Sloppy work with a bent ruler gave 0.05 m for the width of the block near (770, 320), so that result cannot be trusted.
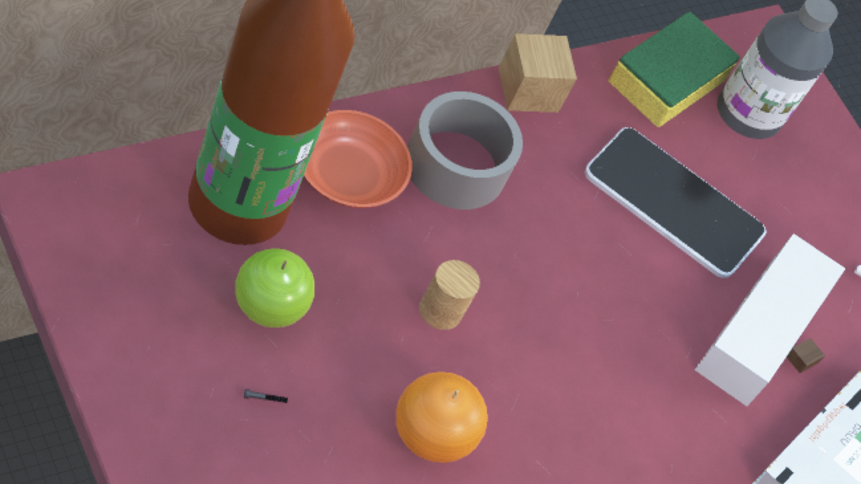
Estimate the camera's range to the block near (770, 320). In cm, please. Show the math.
True span ≈ 5.3 cm
Edges: (744, 301), (797, 338)
Apparent span = √((797 - 744)² + (338 - 301)²) = 65 px
Focal length ≈ 1860 px
Depth = focal length · true span / apparent span = 1860 · 5.3 / 65 = 151.7 cm
